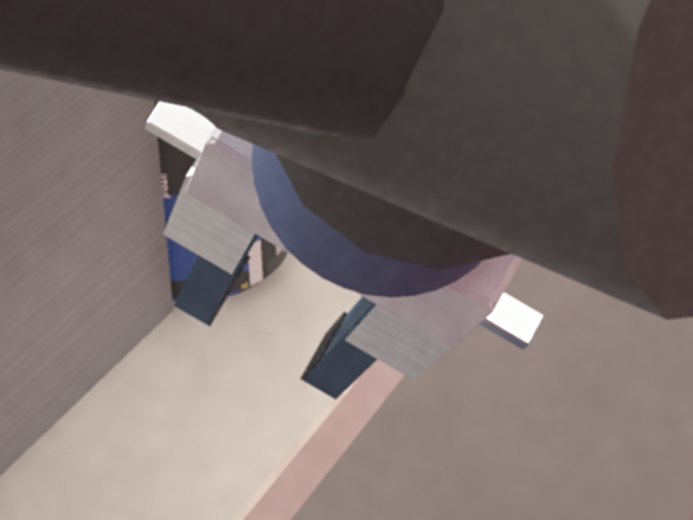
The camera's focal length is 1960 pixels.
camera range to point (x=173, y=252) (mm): 762
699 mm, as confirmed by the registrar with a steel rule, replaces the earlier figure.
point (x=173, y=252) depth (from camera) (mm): 699
